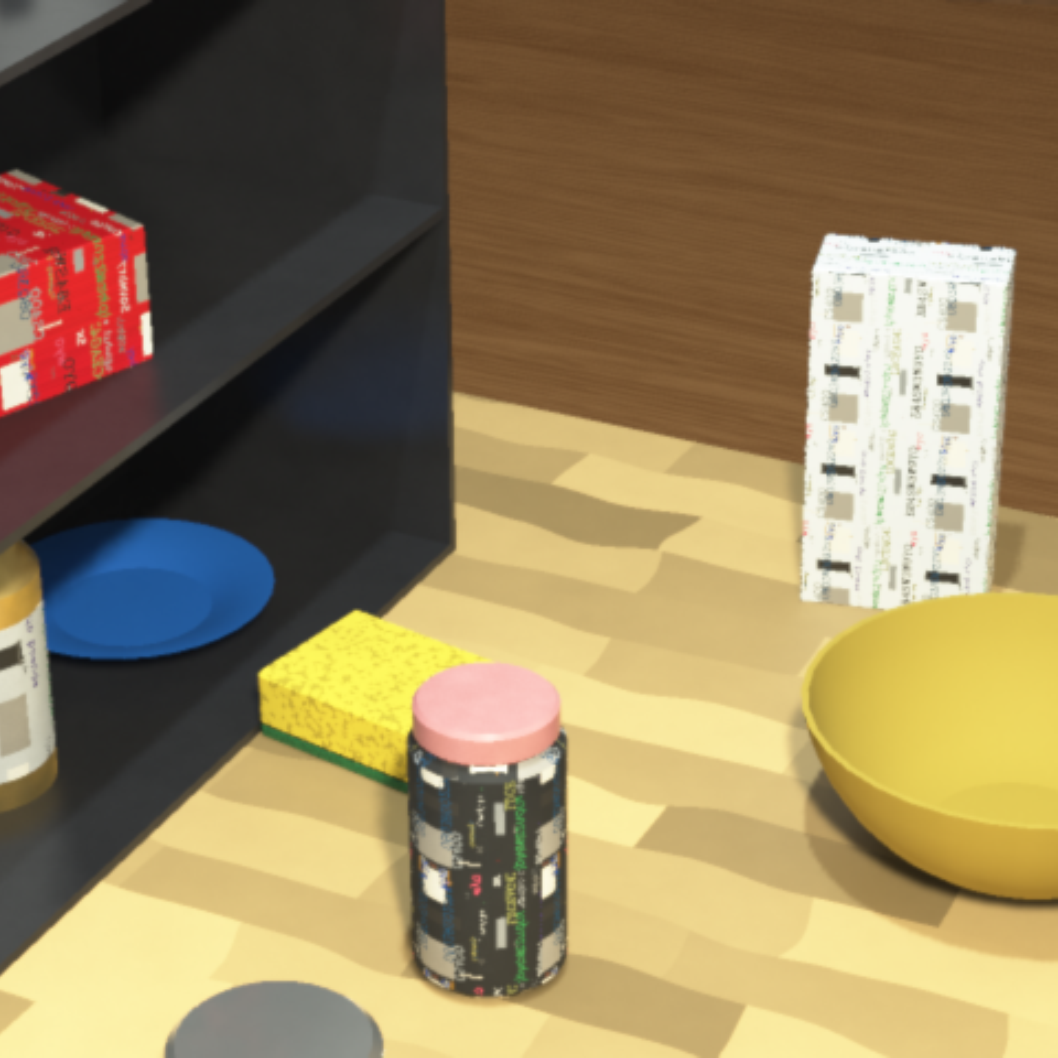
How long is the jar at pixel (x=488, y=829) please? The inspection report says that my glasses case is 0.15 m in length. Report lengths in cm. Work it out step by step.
Distance from the camera ≈ 129.2 cm
Opposite edges: (484, 662), (489, 997)
Size in pixels = √((489 - 484)² + (997 - 662)²) = 335 px
Focal length ≈ 3190 px
Physical size = distance from the camera · size in pixels / focal length = 129.2 · 335 / 3190 = 13.6 cm
